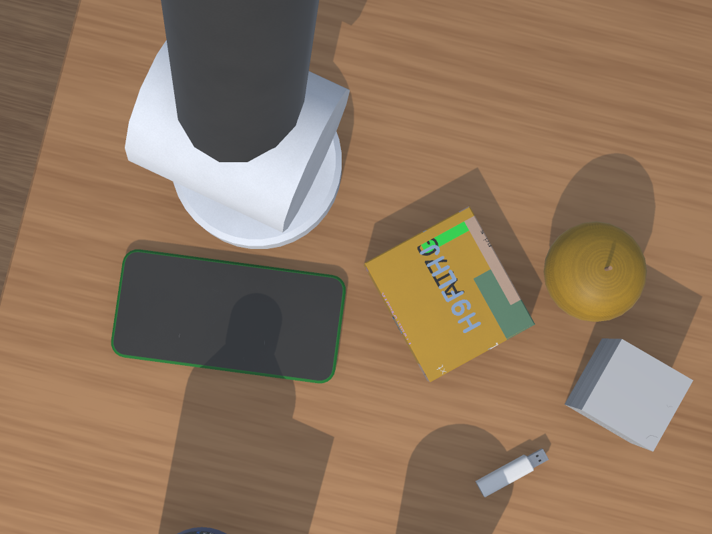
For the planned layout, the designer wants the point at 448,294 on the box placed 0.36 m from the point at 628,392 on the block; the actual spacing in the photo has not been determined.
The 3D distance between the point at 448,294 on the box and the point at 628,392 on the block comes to 0.129 m.
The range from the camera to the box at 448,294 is 0.7 m.
